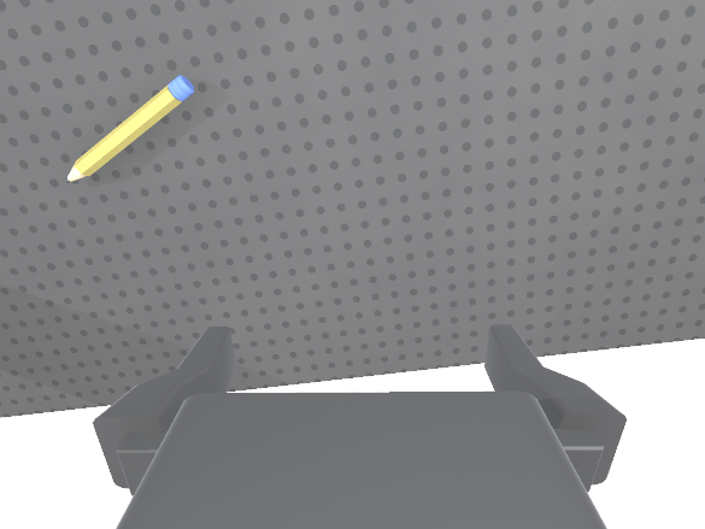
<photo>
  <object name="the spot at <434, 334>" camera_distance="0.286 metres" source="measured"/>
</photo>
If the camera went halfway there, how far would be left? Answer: 0.143 metres
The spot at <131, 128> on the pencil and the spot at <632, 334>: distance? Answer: 0.335 metres
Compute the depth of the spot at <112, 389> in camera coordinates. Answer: 0.311 metres
